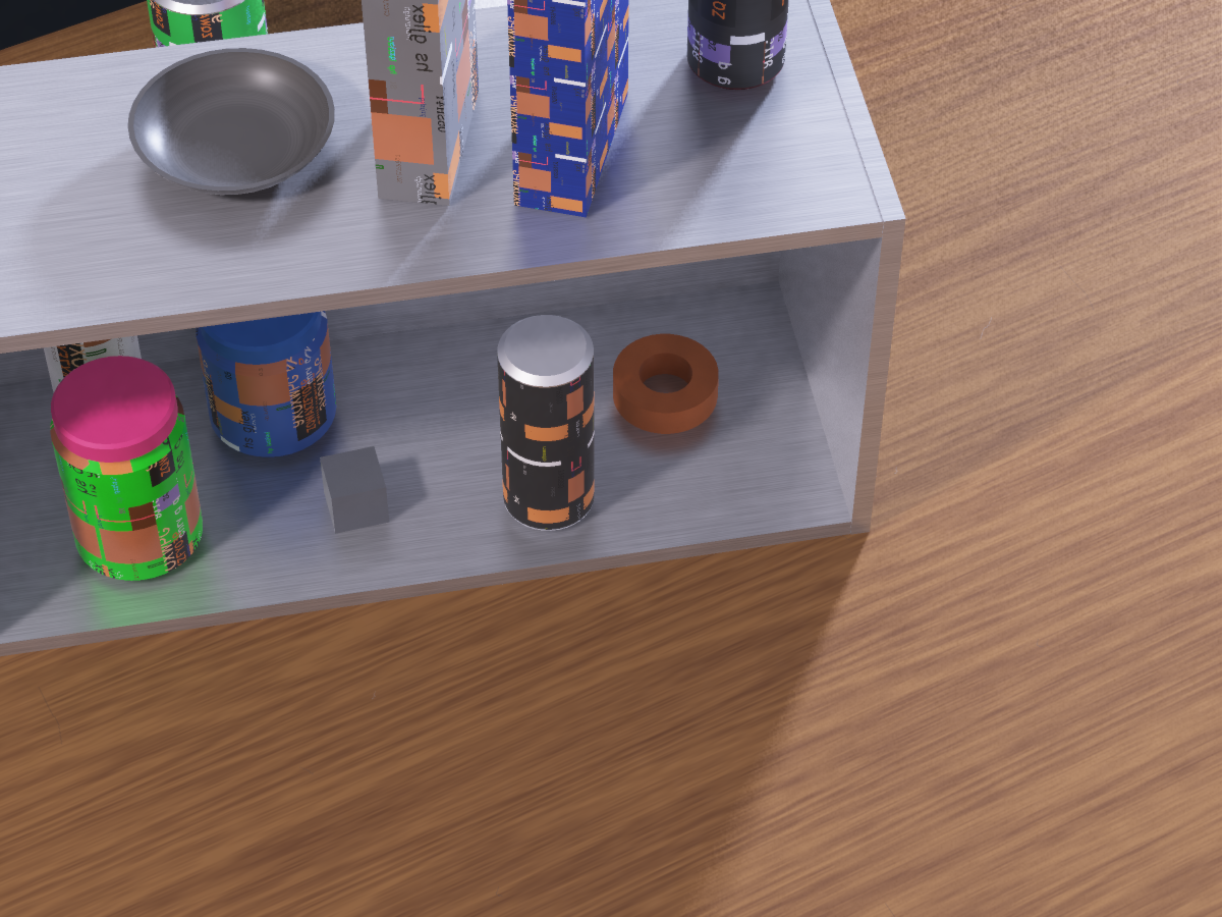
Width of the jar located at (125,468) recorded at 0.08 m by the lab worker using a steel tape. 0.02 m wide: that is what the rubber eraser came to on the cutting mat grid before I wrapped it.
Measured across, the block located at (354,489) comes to 0.04 m.
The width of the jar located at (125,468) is 0.08 m.
